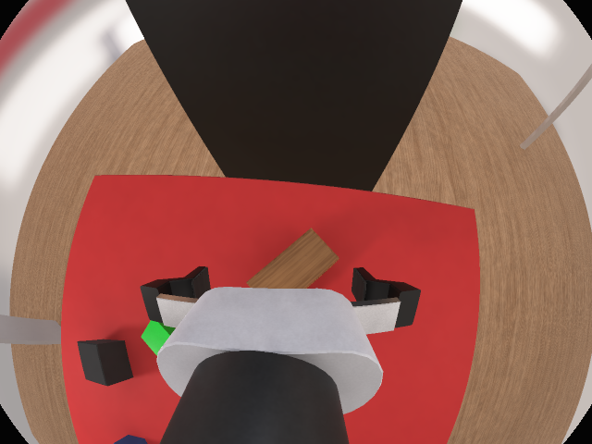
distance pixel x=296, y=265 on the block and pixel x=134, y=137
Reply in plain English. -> ~87.8 inches
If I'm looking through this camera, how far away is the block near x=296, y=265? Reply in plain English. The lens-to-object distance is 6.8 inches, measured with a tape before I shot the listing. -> It's 6.8 inches, as stated.
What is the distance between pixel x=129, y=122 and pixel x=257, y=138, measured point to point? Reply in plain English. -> It comes to 81.5 inches.
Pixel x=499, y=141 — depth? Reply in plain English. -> The depth is 53.8 inches.
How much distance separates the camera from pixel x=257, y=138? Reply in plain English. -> 25.3 inches.
